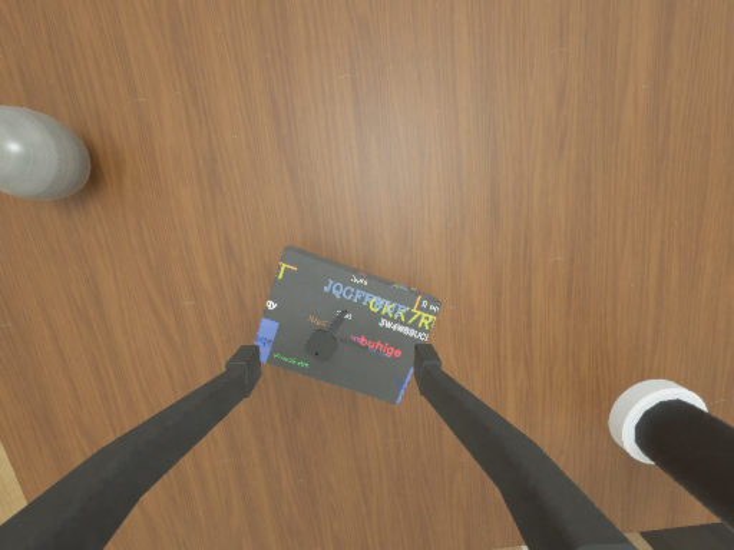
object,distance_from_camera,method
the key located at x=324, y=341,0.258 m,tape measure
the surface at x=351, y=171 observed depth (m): 0.255
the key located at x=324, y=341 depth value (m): 0.258
